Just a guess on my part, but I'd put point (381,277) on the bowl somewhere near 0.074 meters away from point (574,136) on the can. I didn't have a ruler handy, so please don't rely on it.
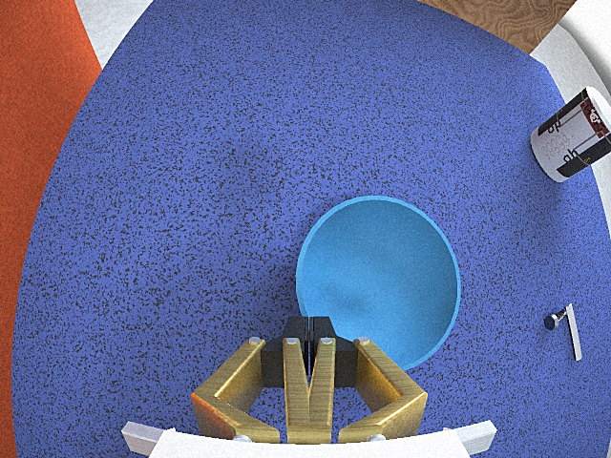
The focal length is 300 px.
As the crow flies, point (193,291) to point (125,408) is 0.094 meters.
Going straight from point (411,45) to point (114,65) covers 0.331 meters.
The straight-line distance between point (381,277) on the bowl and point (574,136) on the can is 0.268 meters.
